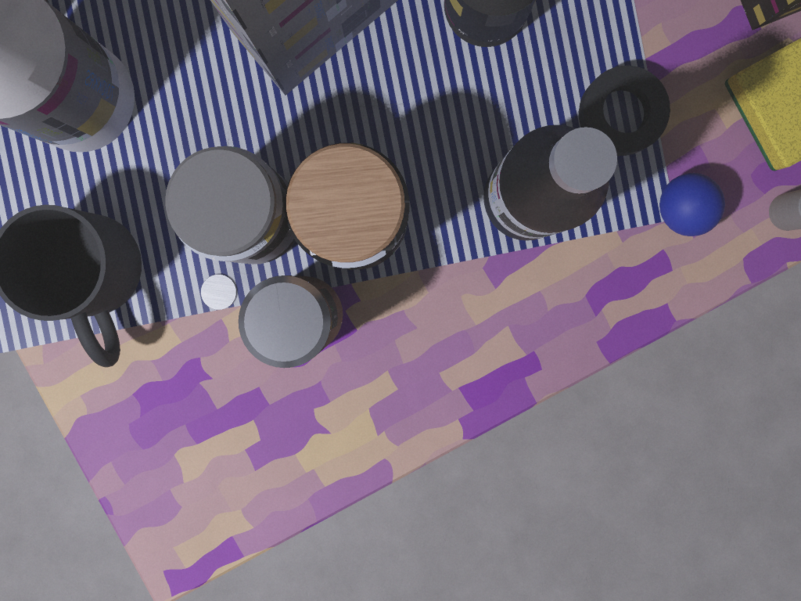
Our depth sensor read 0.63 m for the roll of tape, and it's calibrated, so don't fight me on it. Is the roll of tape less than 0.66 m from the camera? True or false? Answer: True.
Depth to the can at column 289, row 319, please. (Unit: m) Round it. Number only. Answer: 0.53
